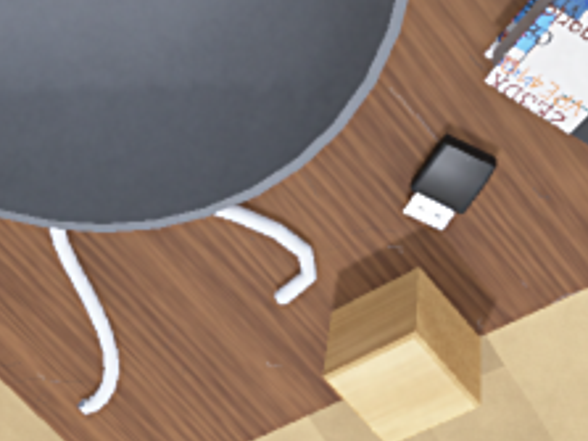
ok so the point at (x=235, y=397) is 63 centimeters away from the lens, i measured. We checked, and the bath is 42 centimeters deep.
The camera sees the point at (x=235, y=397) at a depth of 63 centimeters.
